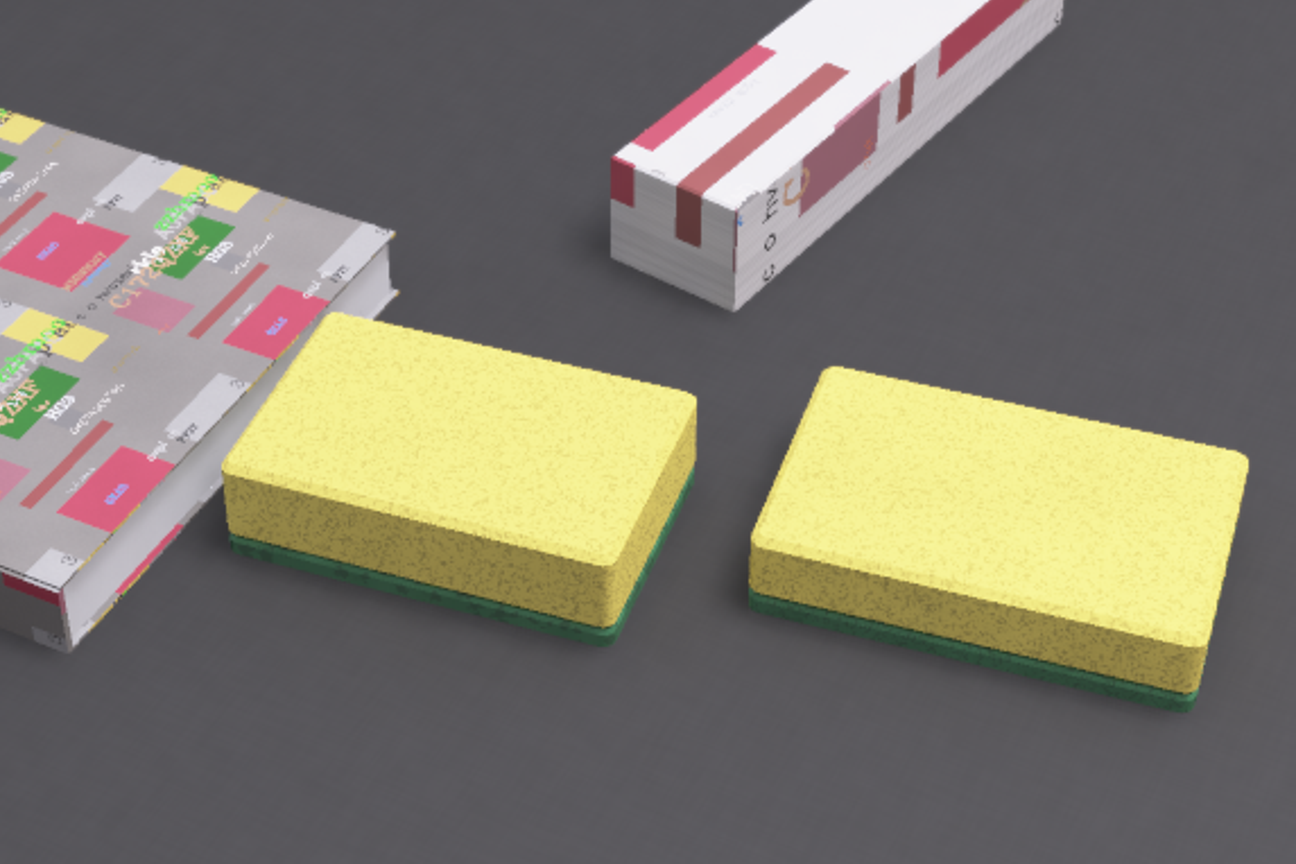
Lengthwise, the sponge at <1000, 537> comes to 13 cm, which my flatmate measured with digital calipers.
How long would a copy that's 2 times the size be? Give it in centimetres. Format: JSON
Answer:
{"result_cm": 26}
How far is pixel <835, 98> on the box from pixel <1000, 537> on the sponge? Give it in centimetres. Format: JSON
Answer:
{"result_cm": 20.7}
